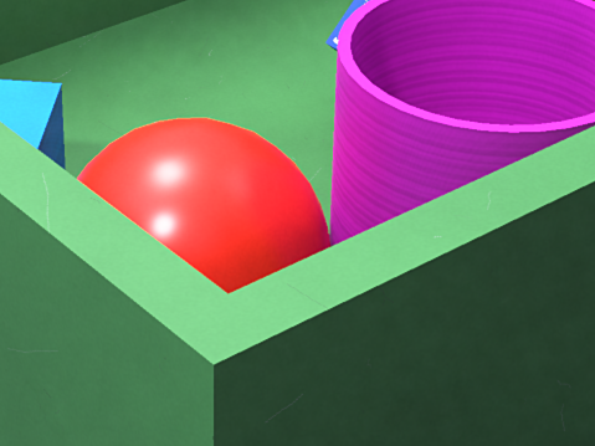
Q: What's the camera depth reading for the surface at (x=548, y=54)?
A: The depth is 19.4 inches.
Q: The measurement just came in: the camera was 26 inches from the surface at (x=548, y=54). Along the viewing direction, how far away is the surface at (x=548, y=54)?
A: Based on your figure, 26 inches.
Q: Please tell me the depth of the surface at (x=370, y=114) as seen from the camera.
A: The camera is 23.3 inches from the surface at (x=370, y=114).
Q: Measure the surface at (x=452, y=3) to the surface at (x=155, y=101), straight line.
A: Straight line: 8.1 inches.
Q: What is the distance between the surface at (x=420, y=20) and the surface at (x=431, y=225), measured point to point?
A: Straight line: 7.8 inches.
